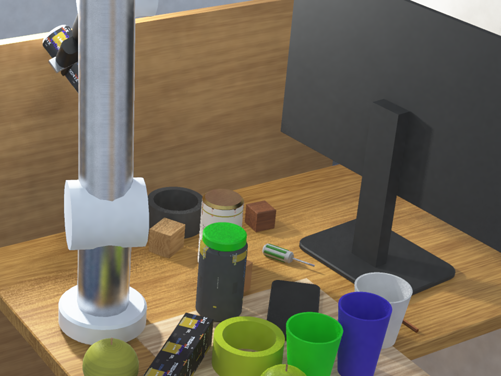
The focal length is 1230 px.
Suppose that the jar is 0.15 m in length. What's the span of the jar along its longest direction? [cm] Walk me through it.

Physical size ≈ 15.0 cm (given)
No estimate is needed, so the answer is 15.0 cm.
